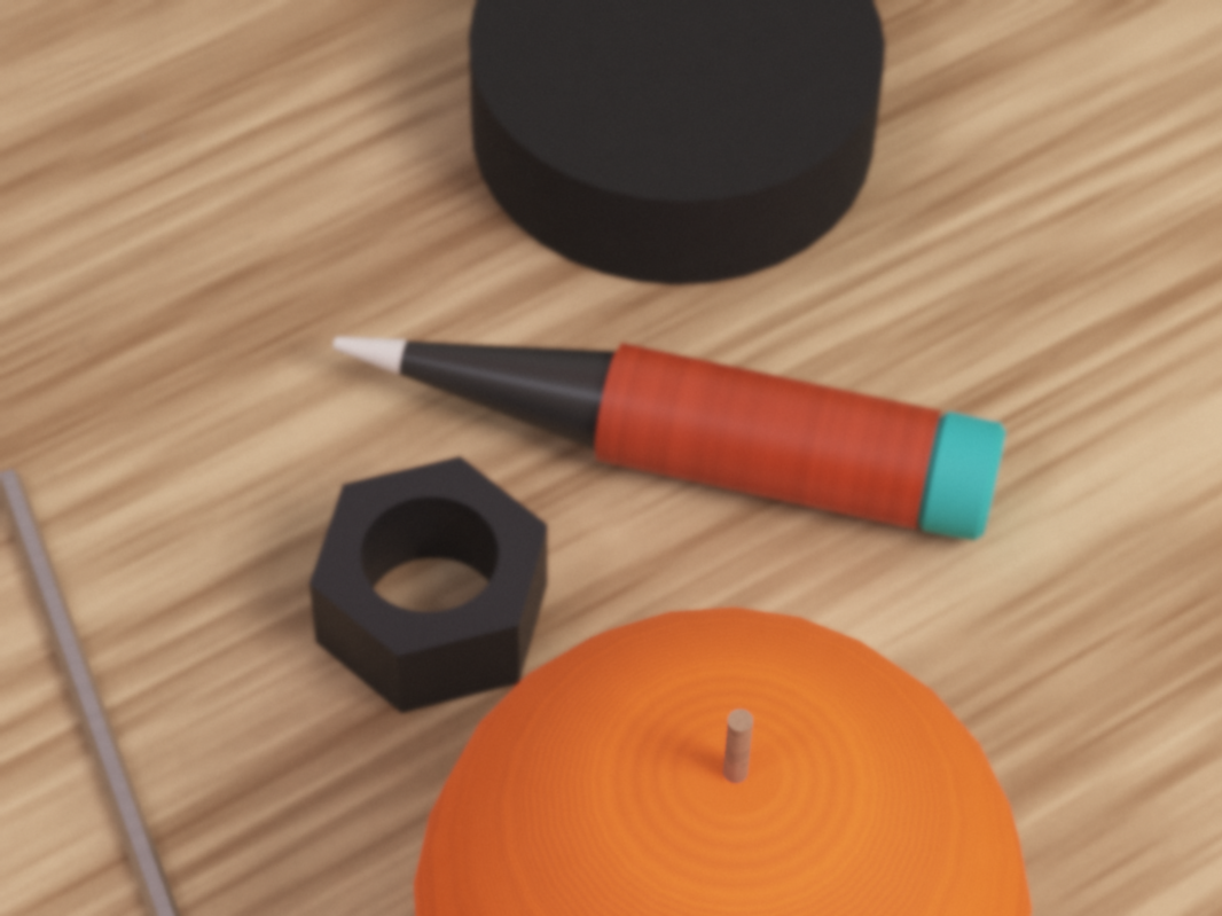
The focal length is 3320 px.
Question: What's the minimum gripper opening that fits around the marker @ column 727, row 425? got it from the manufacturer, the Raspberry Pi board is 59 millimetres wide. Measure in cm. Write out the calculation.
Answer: Depth ≈ 41.6 cm
Opposite edges: (652, 471), (677, 354)
Apparent span = √((677 - 652)² + (471 - 354)²) = 120 px
Actual span = depth × apparent span / focal length = 41.6 × 120 / 3320 = 1.5 cm
